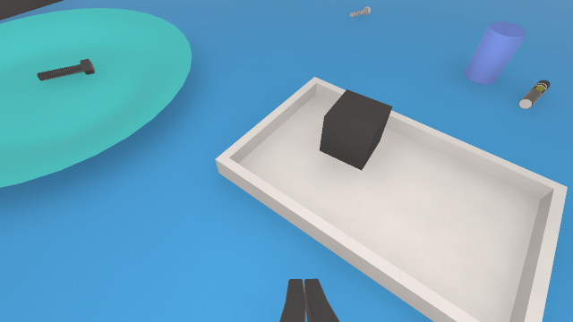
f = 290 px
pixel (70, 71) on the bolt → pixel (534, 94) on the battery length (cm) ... 44
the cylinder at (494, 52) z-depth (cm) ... 27
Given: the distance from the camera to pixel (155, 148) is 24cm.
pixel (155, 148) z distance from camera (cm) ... 24
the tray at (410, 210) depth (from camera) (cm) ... 20
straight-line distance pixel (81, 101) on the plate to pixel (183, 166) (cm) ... 13
